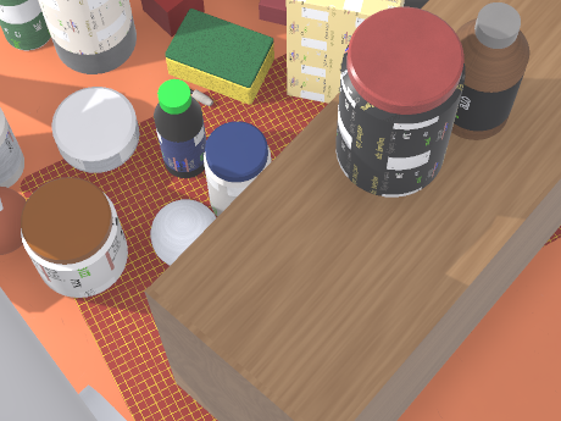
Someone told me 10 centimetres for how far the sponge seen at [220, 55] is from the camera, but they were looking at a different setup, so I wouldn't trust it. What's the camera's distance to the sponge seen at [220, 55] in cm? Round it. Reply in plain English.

Around 117 centimetres.

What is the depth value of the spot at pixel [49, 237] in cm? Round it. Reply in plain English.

103 centimetres.

